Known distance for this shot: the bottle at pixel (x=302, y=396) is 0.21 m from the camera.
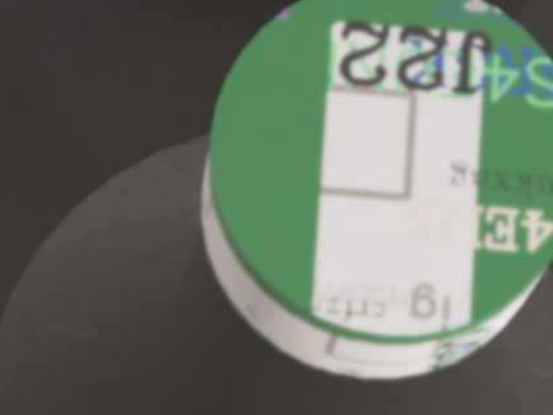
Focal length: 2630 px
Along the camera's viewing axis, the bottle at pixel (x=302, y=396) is 0.21 m out.
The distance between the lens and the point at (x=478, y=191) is 0.187 m.
